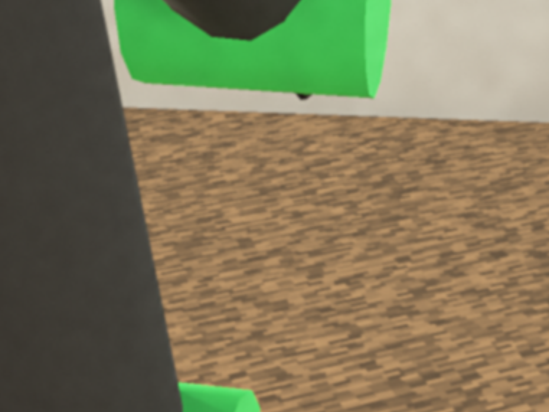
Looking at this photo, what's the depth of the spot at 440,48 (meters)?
3.5m.

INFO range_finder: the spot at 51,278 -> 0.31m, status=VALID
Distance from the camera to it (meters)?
0.31m, as you mentioned.

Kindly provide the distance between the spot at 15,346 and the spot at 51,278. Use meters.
0.024m

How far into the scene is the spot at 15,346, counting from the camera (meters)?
It's 0.323m away.

